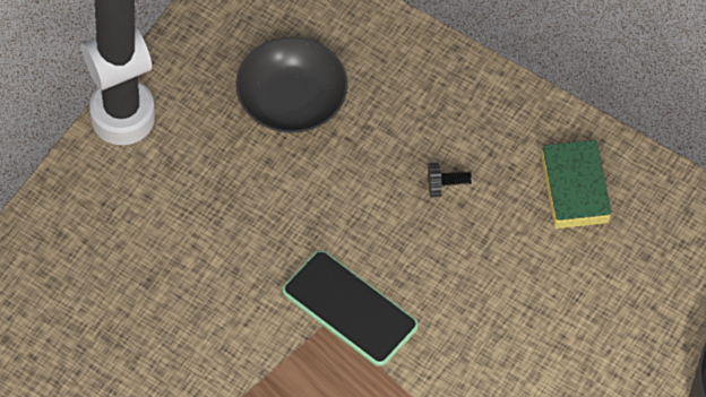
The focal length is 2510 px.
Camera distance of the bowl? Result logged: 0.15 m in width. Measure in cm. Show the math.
Physical span = 15.0 cm (as stated)
Edges: (238, 95), (346, 74)
Span in pixels = √((346 - 238)² + (95 - 74)²) = 110 px
Depth = focal length × physical span / span in pixels = 2510 × 15.0 / 110 = 342.3 cm
